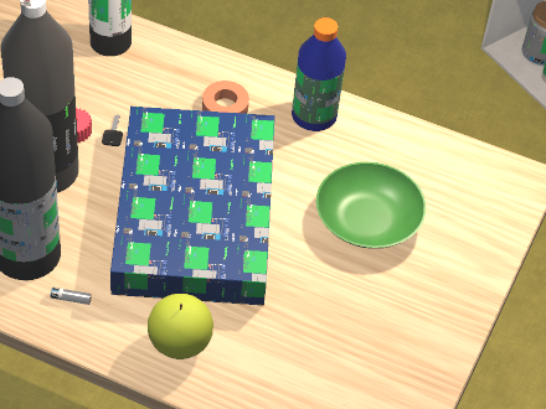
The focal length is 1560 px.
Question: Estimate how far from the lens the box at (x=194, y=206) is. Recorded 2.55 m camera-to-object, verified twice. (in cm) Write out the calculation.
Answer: Depth = 255.0 cm (given)
Answer: 255.0 cm
